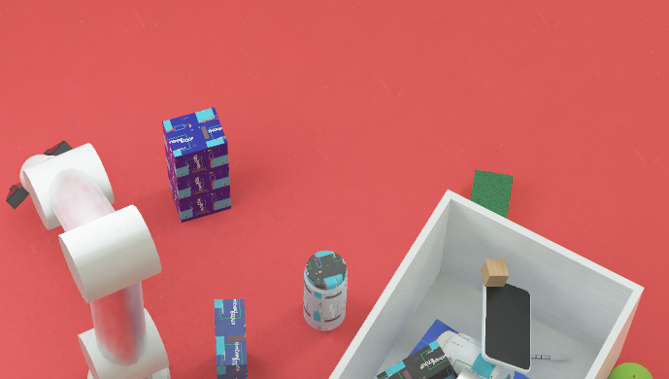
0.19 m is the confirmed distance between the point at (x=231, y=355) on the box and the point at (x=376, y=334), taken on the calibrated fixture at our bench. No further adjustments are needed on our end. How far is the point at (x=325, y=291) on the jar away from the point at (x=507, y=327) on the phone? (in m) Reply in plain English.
Straight-line distance, the point at (x=325, y=291) on the jar to the point at (x=507, y=327) on the phone: 0.25 m.
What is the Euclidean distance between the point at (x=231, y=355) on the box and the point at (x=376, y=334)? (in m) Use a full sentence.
From the point at (x=231, y=355) on the box to the point at (x=376, y=334) it is 0.19 m.
